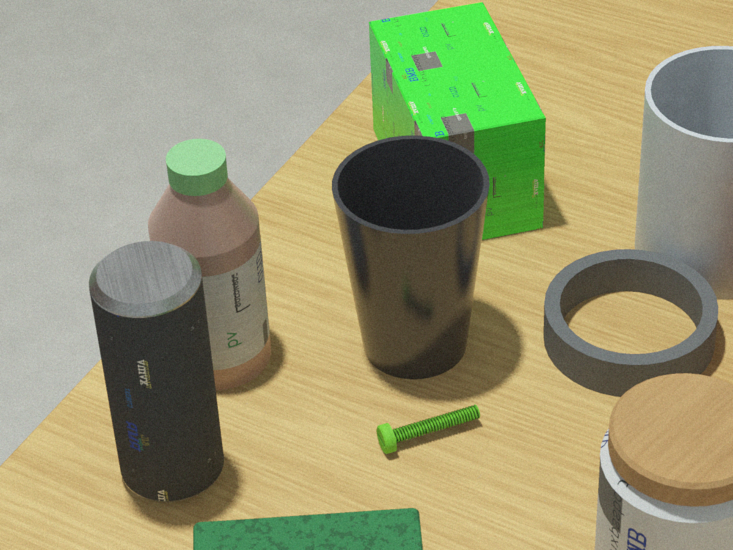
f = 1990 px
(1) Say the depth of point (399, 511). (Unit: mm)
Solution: 938 mm.
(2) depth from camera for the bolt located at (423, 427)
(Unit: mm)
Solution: 1022 mm.
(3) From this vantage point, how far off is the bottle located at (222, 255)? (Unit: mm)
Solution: 1002 mm.
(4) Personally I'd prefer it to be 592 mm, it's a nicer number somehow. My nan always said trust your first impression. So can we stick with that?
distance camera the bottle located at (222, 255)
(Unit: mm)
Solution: 1002 mm.
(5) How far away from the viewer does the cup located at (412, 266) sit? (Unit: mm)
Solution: 998 mm.
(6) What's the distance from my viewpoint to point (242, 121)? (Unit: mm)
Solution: 2458 mm.
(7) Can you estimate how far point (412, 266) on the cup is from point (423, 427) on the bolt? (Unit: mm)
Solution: 86 mm.
